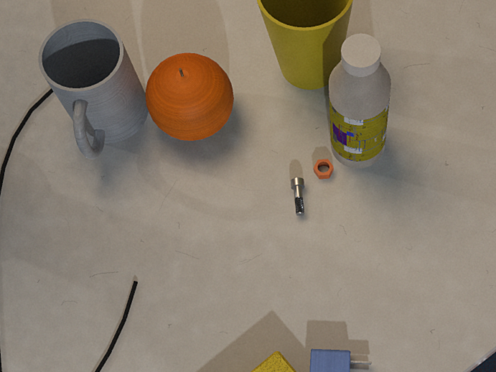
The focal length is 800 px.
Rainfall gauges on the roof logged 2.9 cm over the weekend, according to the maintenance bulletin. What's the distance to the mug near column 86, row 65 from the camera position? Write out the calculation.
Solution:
Actual size ≈ 6.8 cm
Edge pixels: (59, 101), (132, 65)
Size in the image = √((132 − 59)² + (101 − 65)²) = 81 px
Distance = focal length × actual size / size in the image = 800 × 6.8 / 81 = 67.2 cm
